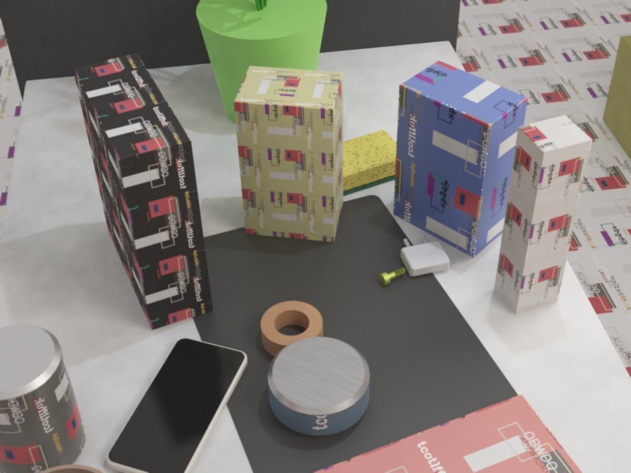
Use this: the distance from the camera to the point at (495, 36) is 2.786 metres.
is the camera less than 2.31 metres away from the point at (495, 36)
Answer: no
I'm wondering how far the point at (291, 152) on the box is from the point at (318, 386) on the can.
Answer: 0.237 metres
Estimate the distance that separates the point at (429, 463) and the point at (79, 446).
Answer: 0.28 metres
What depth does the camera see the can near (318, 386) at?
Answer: 0.756 metres
